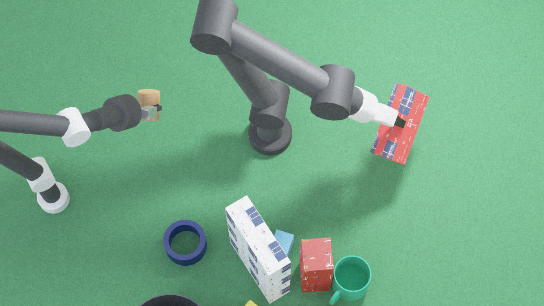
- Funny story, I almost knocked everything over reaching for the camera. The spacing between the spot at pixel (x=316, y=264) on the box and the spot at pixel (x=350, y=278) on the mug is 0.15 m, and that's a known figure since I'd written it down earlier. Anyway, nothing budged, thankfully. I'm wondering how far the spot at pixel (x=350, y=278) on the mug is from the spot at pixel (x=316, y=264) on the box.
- 0.15 m
